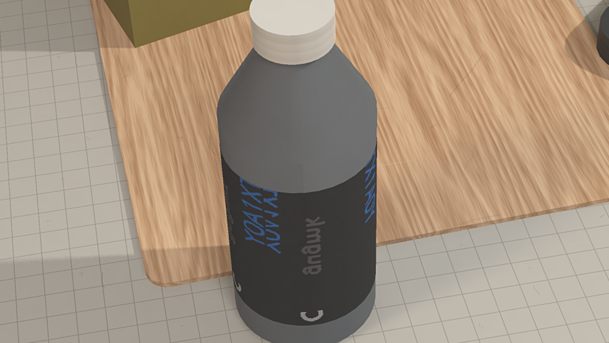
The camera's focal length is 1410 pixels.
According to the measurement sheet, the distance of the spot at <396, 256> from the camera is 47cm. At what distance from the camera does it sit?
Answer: 47cm
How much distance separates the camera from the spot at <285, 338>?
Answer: approximately 43.8cm
